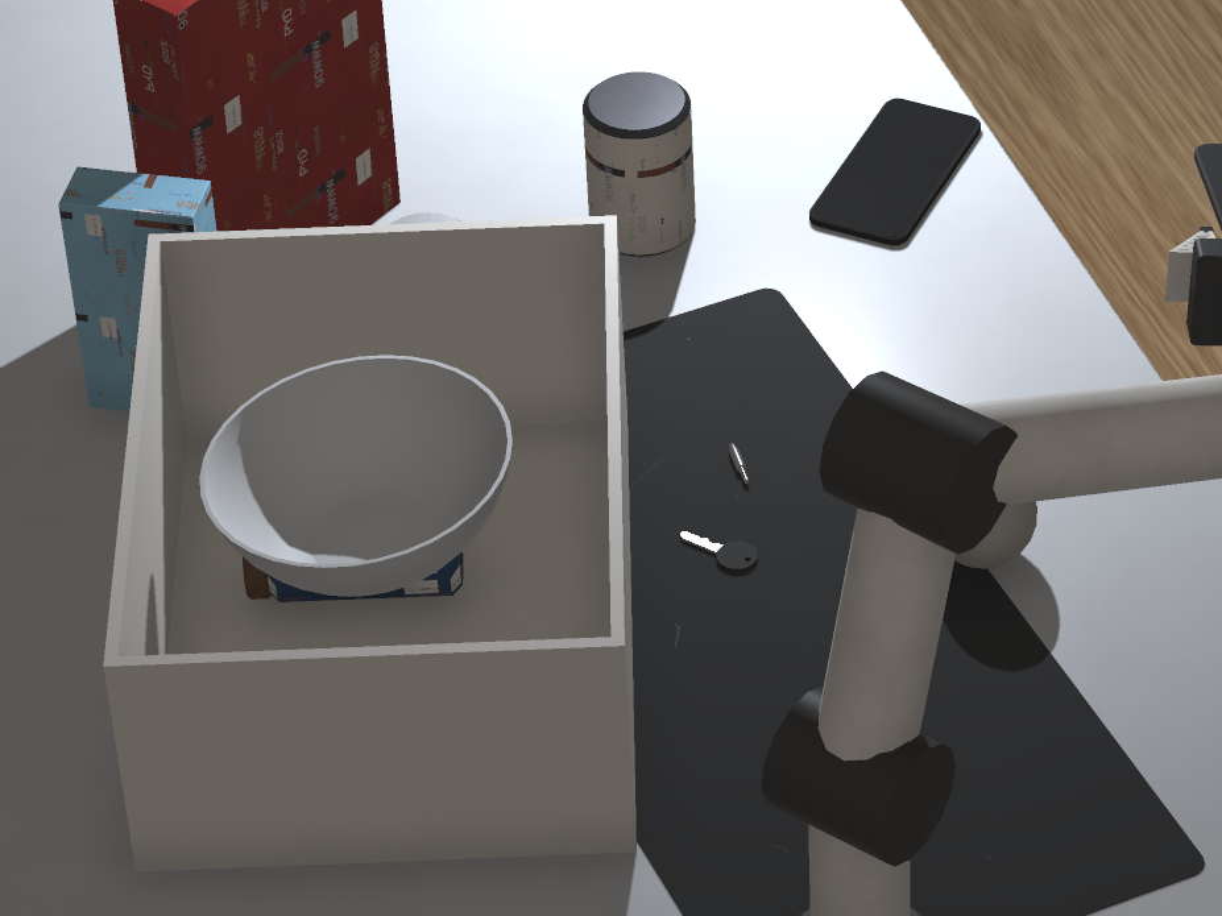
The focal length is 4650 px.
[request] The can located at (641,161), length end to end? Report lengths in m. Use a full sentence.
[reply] The longest visible dimension of the can located at (641,161) is 0.13 metres.
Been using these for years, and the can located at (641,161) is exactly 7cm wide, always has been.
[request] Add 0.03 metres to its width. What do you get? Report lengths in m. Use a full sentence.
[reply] Going by the figure you gave, it's 0.1 metres.
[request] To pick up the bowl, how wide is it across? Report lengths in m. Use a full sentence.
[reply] In reality, the bowl is 0.19 metres wide.
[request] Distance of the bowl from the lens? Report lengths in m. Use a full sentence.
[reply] The bowl sits 2.85 metres from the camera.
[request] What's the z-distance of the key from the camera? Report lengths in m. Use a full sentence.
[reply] The camera is separated from the key by 2.89 metres.
